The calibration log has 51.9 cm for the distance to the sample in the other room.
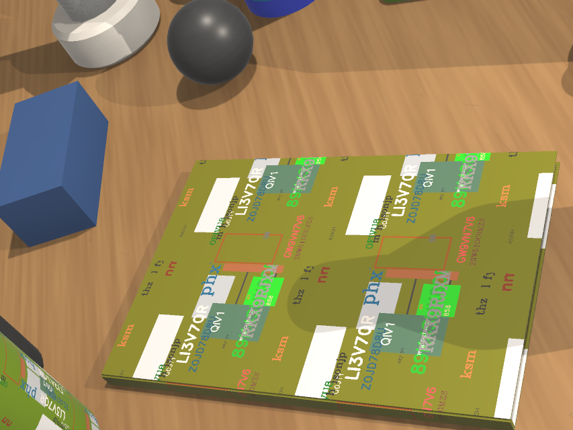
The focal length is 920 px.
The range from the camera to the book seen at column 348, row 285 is 46.3 cm.
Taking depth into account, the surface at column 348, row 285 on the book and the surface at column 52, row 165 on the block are 21.4 cm apart.
